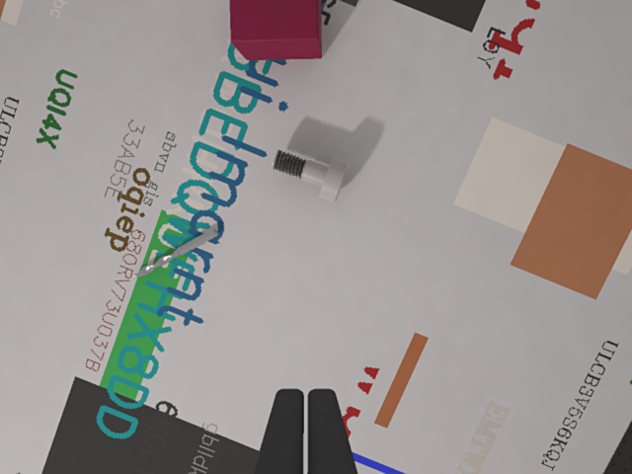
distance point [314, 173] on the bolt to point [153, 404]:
6.9 in
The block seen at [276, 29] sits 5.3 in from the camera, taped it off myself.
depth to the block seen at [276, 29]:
5.3 in
